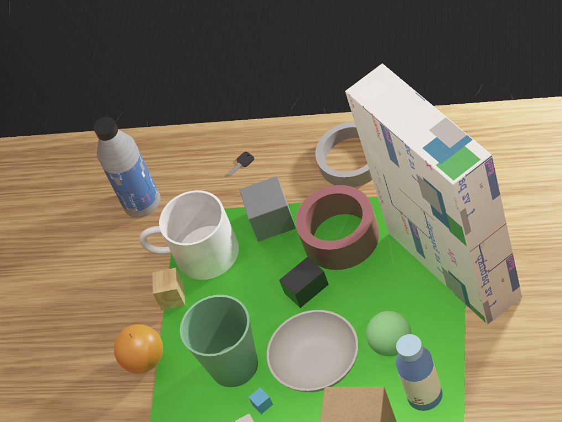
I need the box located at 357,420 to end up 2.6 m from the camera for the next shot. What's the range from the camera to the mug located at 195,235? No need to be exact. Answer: 2.4 m.
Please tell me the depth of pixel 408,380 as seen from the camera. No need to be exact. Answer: 2.1 m.
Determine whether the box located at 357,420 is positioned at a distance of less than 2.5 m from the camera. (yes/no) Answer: Yes.
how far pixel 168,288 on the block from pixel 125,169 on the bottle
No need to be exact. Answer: 0.2 m.
